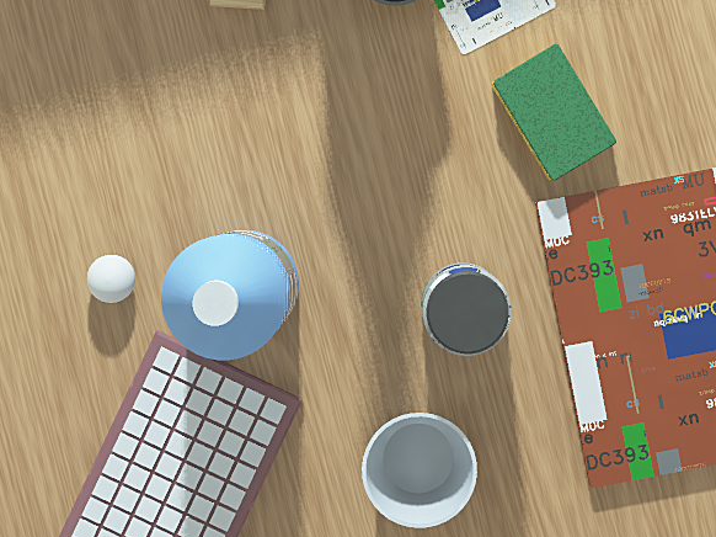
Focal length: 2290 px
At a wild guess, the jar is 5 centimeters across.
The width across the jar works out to 7 centimeters.
